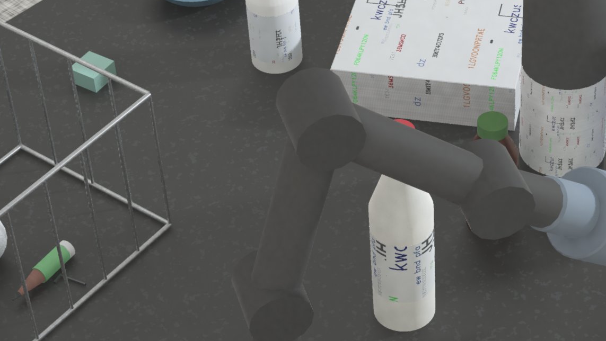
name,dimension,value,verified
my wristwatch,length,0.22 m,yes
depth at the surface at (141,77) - 2.01 m
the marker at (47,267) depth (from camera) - 1.76 m
